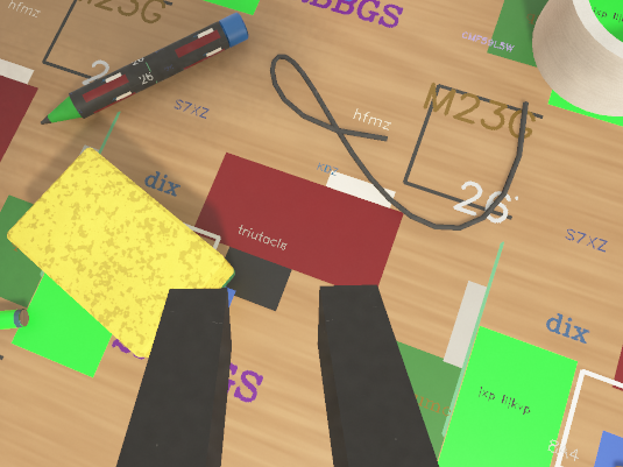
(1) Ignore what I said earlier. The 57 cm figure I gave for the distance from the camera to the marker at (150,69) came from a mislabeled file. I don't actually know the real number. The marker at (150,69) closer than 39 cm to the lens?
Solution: Yes.
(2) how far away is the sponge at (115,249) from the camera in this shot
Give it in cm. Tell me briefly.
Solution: The sponge at (115,249) is at a depth of 25 cm.
